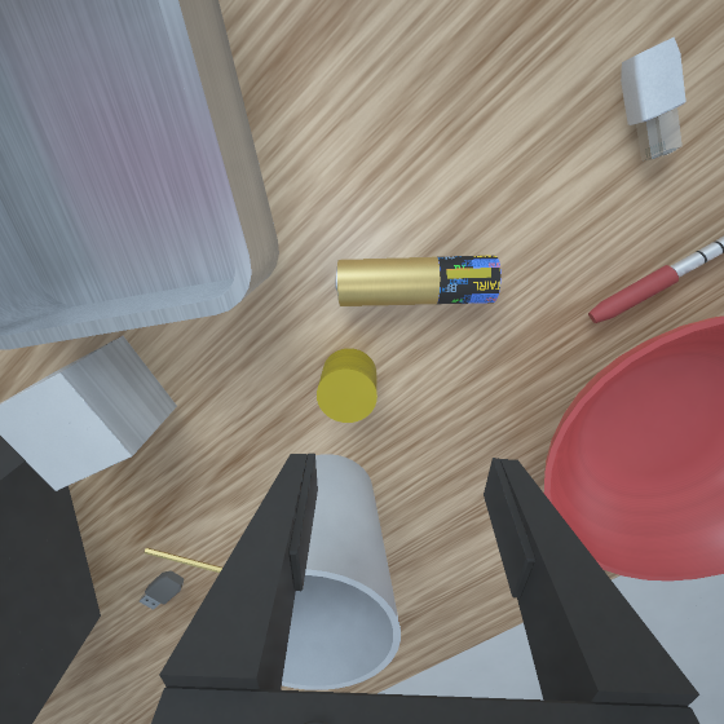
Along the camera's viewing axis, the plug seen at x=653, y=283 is 18.2 centimetres out.
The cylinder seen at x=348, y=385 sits 18.7 centimetres from the camera.
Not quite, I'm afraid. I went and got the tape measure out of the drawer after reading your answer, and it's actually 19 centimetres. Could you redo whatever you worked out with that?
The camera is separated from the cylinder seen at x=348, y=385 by 19 centimetres.
